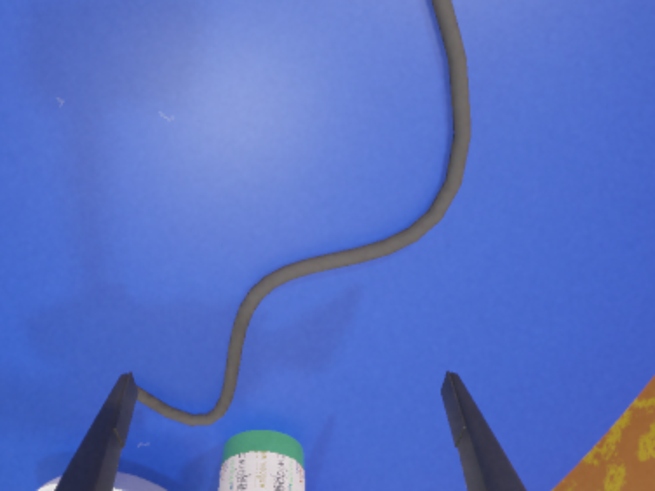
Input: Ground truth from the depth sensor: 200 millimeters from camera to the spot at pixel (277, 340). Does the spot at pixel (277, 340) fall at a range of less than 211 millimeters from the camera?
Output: Yes.
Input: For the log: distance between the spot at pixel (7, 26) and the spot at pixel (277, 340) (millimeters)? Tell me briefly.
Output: 151 millimeters
